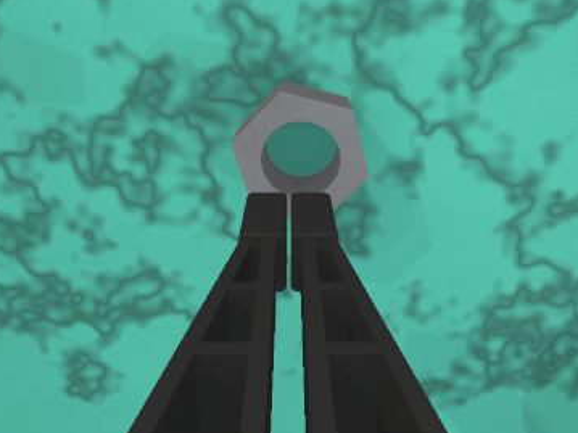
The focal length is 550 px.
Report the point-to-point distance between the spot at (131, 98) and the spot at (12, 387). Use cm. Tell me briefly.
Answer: roughly 11.1 cm
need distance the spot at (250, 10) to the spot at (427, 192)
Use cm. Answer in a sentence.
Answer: It comes to 7.2 cm.
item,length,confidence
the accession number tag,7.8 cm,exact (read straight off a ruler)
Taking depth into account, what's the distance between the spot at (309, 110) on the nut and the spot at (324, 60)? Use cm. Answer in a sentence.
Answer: I get 2 cm.
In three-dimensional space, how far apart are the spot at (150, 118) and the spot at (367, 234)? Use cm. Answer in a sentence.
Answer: It's about 7.3 cm.
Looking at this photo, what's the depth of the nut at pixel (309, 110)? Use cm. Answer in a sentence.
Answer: The nut at pixel (309, 110) sits about 13.6 cm away.
